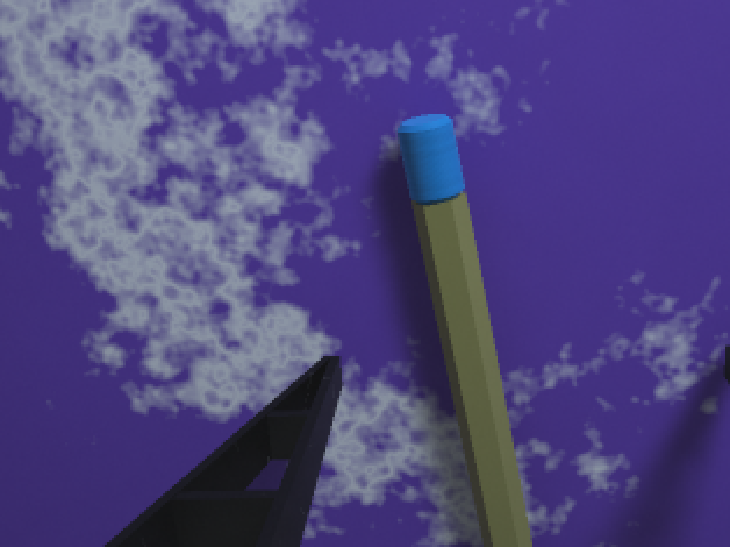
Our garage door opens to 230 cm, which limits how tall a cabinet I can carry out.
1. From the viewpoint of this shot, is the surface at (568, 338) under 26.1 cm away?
Yes.
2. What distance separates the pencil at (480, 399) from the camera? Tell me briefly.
Looks like 15.1 cm.
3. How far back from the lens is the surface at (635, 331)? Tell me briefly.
About 15.1 cm from the camera.
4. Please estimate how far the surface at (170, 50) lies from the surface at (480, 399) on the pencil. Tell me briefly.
~8.4 cm
